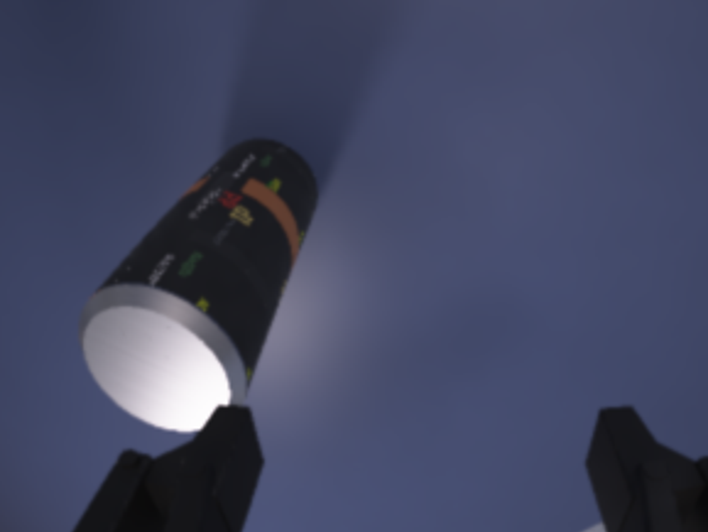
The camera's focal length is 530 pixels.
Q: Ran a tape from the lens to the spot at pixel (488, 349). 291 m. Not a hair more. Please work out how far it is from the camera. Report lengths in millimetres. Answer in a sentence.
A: 291 m can't be right. It looks like about 291 mm.
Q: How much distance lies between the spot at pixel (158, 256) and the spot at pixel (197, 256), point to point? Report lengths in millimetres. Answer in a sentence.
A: I'd say 11 mm.
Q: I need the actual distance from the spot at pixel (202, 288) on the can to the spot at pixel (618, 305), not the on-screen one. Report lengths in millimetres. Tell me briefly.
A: ~229 mm
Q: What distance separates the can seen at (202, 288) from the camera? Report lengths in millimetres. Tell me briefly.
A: Maybe 138 mm.
